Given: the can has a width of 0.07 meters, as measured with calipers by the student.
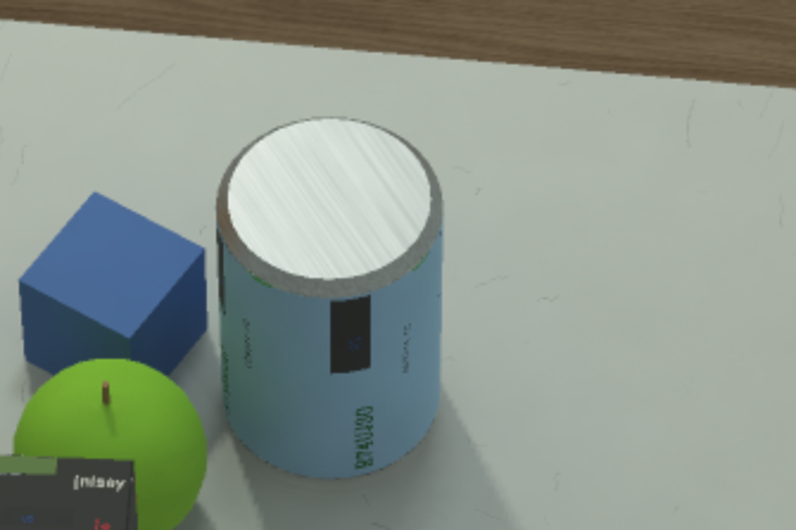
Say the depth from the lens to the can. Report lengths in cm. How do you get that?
True span = 7.0 cm (given)
Edge pixels: (219, 298), (440, 298)
Span in pixels = 440 − 219 = 221 px
Focal length ≈ 5920 px
Depth = focal length × true span / span in pixels = 5920 × 7.0 / 221 = 187.5 cm
